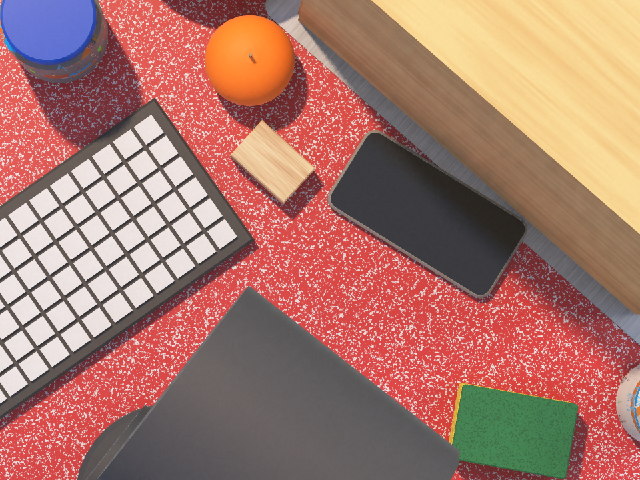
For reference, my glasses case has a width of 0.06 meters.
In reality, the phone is 0.07 meters wide.
